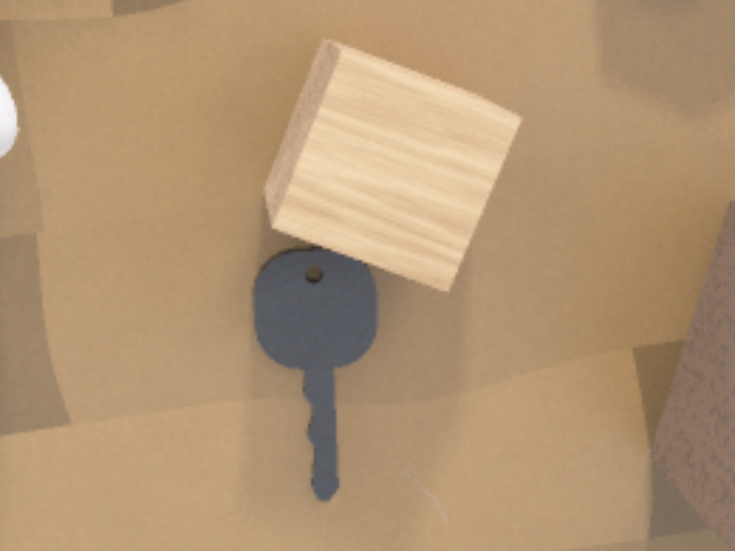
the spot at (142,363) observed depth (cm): 25.2
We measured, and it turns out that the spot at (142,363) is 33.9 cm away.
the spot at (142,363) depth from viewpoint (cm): 33.9
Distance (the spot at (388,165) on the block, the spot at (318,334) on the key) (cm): 7.4
